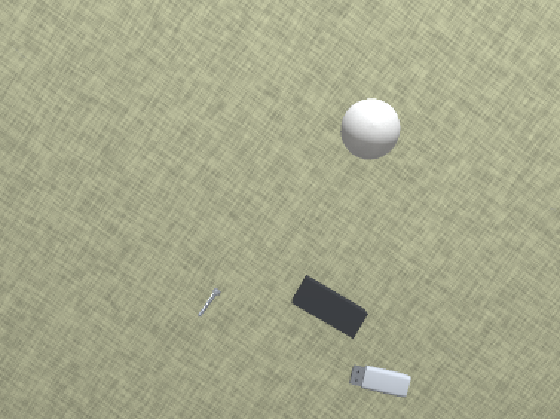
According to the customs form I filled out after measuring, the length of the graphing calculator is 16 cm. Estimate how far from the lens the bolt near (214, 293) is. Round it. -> The camera sees the bolt near (214, 293) at a depth of 34 cm.
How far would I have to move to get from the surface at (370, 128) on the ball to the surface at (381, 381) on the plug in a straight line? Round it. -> Between the surface at (370, 128) on the ball and the surface at (381, 381) on the plug, the distance is 18 cm.
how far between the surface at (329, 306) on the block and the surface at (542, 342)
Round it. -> From the surface at (329, 306) on the block to the surface at (542, 342) it is 16 cm.
